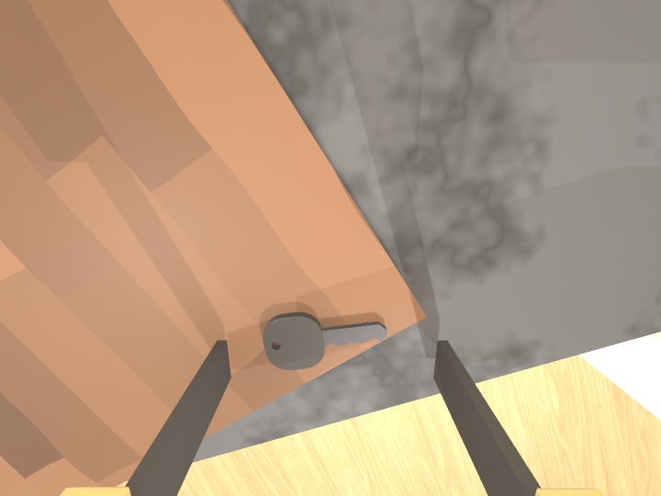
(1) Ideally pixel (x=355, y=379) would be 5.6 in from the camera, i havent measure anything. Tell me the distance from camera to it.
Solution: 5.5 in.
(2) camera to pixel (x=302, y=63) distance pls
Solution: 4.2 in.
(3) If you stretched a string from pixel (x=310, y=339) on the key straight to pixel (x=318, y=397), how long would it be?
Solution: 1.4 in.
